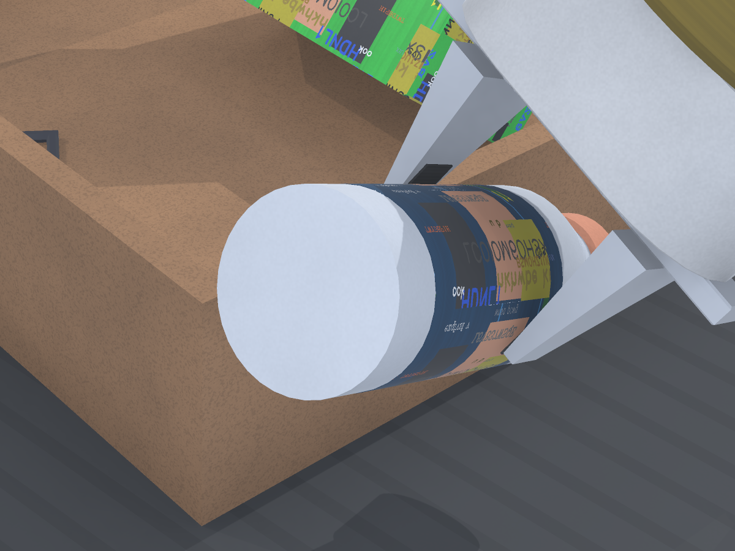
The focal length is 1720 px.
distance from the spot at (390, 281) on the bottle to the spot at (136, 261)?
11 cm.
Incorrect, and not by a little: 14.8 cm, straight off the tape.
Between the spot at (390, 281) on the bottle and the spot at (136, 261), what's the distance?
14.8 cm.
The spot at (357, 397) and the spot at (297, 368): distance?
17.3 cm.
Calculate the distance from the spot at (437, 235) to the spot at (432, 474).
18.4 cm.
